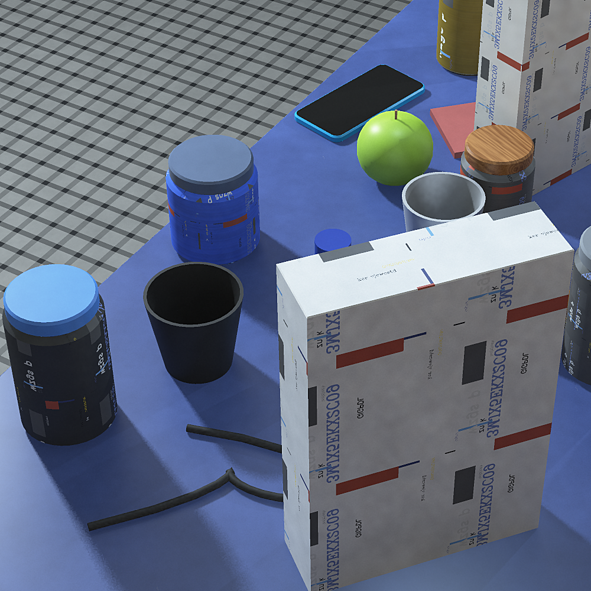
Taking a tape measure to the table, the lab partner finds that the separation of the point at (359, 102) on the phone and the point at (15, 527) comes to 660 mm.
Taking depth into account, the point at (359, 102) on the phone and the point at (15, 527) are 660 mm apart.
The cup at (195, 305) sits 1373 mm from the camera.
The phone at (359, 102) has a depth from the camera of 1667 mm.
